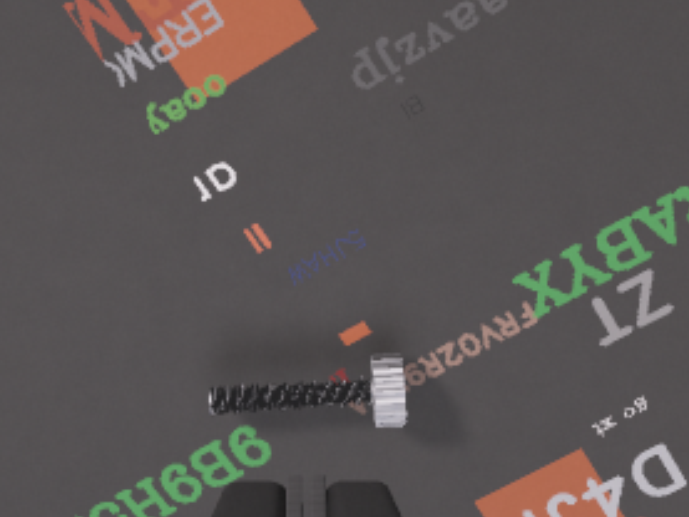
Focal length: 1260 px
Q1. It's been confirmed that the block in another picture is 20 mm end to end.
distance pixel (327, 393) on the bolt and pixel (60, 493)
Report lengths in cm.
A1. 6.3cm

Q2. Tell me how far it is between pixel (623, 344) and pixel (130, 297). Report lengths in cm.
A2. 9.8cm

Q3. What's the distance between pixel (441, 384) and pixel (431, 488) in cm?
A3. 2.6cm

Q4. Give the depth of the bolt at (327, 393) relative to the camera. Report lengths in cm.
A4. 24.3cm

